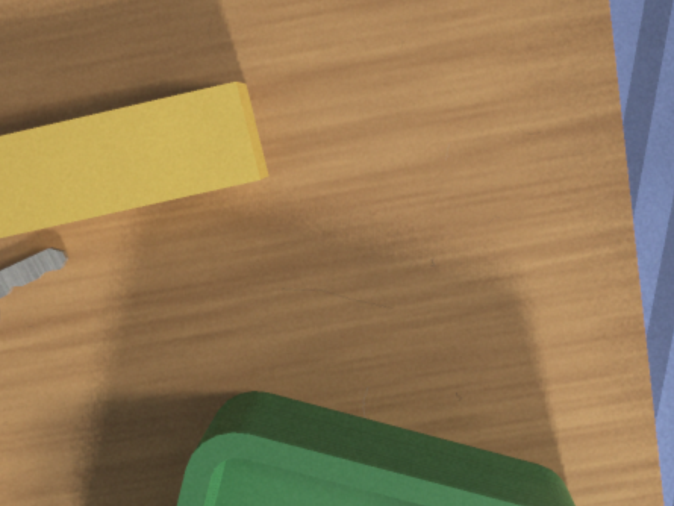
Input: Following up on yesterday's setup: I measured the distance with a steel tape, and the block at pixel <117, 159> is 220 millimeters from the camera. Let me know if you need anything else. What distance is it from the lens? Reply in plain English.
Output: The block at pixel <117, 159> is at a depth of 220 millimeters.
